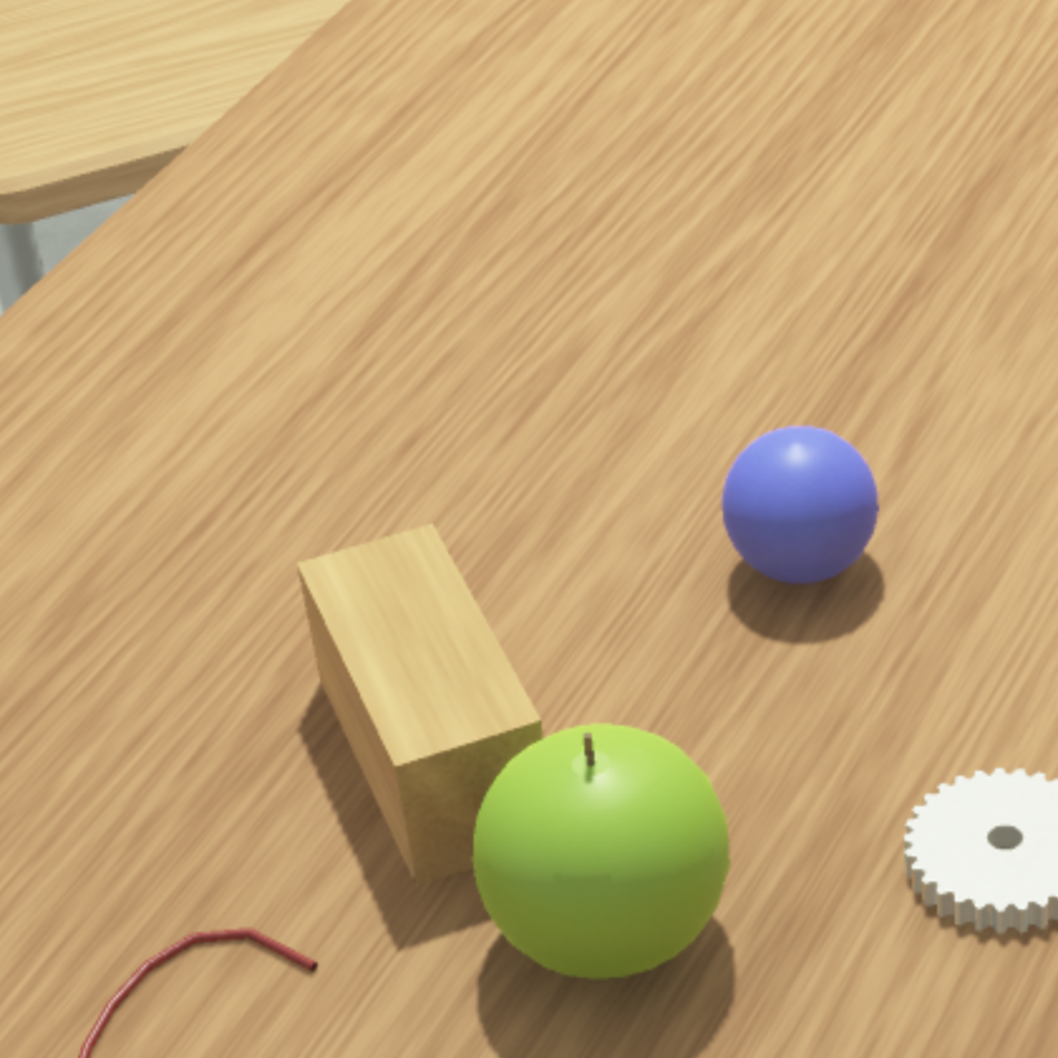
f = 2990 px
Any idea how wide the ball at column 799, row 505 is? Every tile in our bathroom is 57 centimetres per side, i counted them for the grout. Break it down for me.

Distance from the camera ≈ 93.3 cm
Endpoints: (745, 559), (856, 448)
Apparent size = √((856 - 745)² + (559 - 448)²) = 157 px
Physical size = distance from the camera × apparent size / focal length = 93.3 × 157 / 2990 = 4.9 cm
